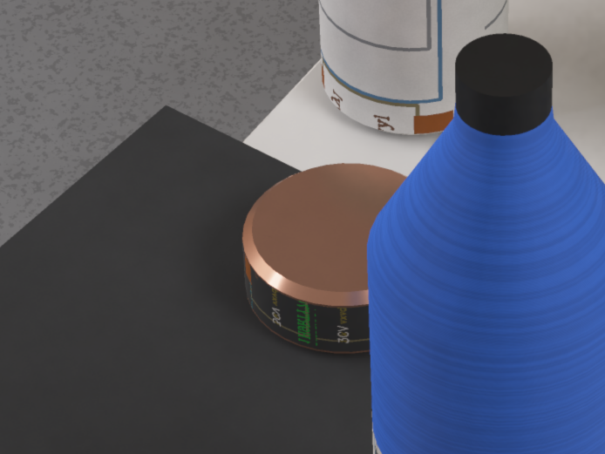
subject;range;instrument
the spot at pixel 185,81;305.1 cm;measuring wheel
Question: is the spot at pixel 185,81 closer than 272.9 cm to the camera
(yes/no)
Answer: no

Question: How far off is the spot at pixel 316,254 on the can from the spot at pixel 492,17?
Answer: I get 16.9 cm.

